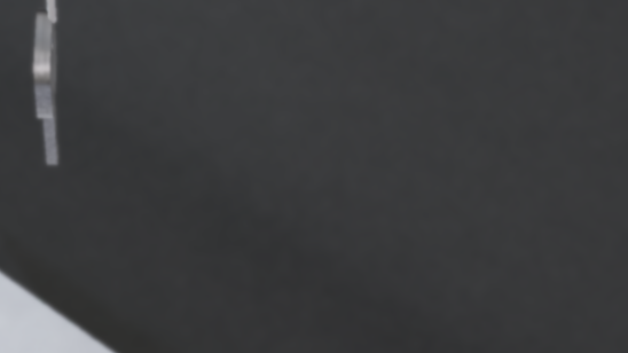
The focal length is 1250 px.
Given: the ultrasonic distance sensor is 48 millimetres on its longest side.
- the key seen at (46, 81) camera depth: 287 millimetres
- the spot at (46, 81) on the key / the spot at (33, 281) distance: 758 millimetres
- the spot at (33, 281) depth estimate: 1017 millimetres
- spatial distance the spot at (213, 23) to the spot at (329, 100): 73 millimetres
